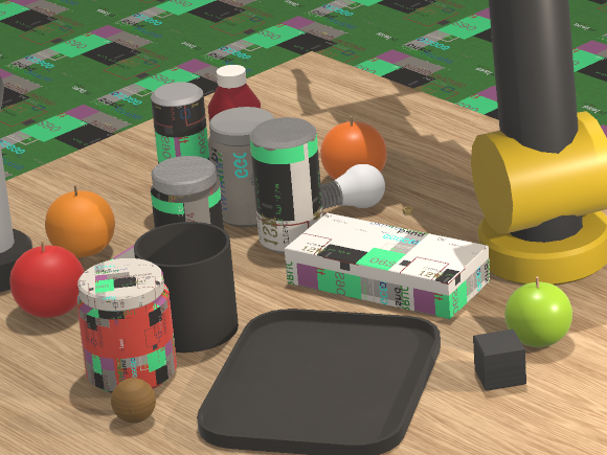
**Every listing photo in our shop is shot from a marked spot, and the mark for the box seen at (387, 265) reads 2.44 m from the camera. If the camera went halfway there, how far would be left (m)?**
1.22

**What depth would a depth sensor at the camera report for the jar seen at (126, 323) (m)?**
2.3

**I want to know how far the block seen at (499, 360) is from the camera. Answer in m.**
2.28

